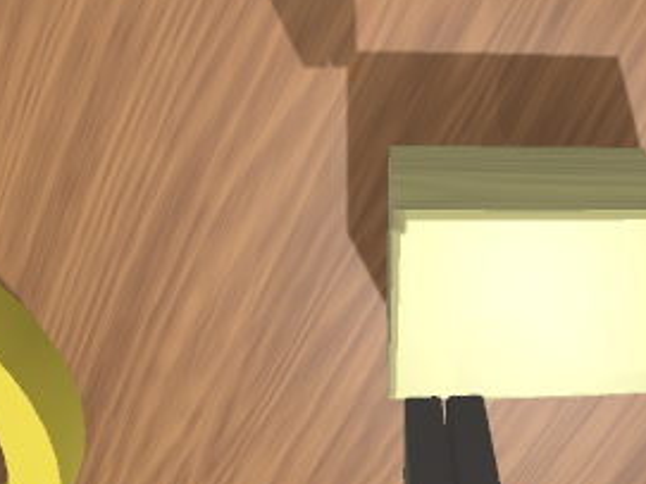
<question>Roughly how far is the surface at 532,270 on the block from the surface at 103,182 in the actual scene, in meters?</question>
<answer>0.106</answer>
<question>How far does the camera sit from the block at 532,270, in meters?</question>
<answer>0.16</answer>
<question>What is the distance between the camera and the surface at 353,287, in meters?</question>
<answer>0.211</answer>
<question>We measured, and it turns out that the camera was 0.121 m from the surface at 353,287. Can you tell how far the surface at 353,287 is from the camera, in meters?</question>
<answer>0.121</answer>
